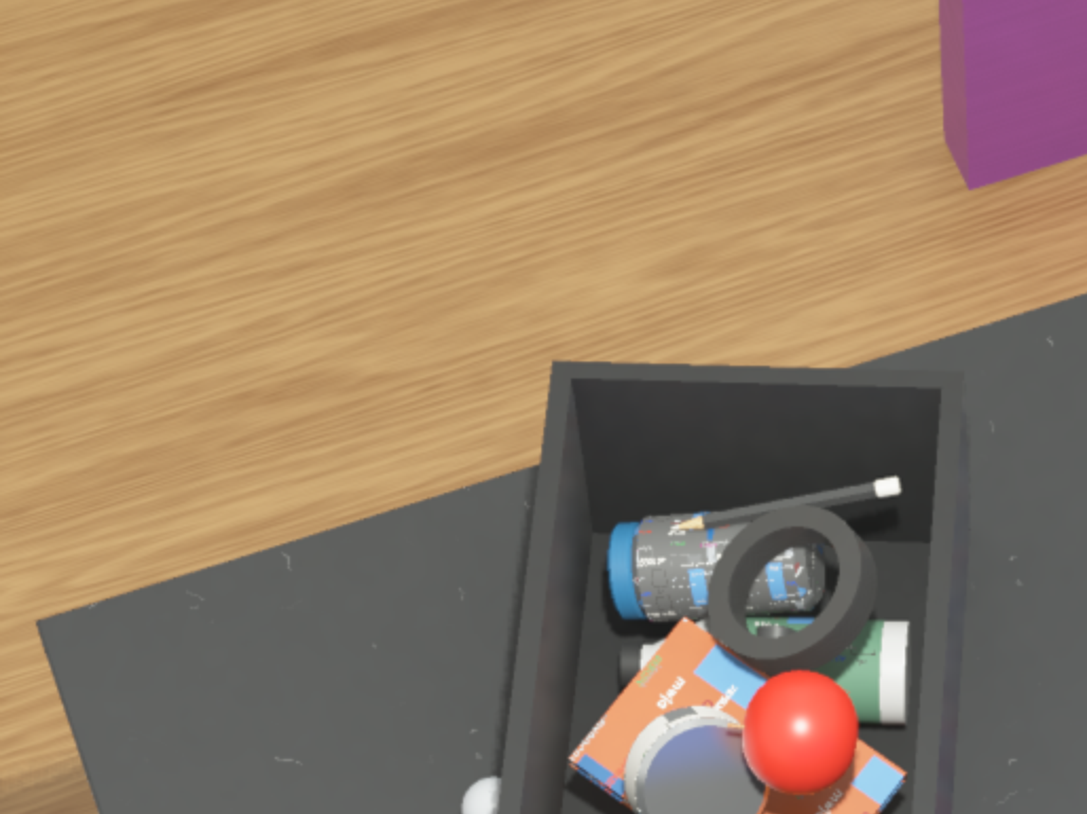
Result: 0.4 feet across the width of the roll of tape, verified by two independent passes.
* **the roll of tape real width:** 0.4 feet
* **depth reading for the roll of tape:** 12.5 feet
